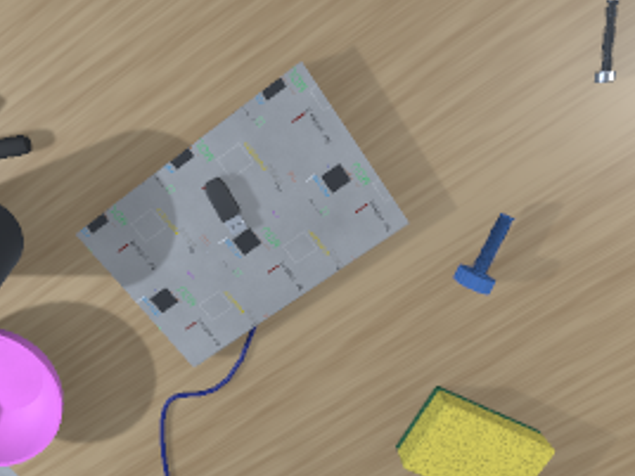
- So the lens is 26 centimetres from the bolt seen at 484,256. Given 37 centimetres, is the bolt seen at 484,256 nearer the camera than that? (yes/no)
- Yes
